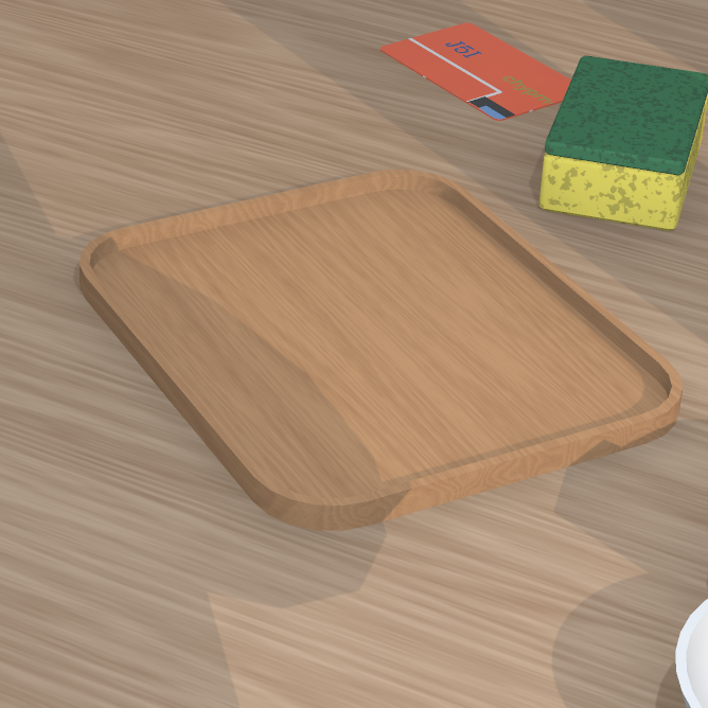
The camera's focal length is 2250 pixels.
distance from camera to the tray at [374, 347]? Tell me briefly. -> The depth is 80.9 cm.
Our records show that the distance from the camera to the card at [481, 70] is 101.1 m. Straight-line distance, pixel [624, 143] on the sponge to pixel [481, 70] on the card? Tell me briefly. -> The distance is about 13.9 cm.
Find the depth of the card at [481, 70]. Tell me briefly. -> 101.1 m can't be right. It looks like about 101.1 cm.
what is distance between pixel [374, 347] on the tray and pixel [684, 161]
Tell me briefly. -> 15.8 cm
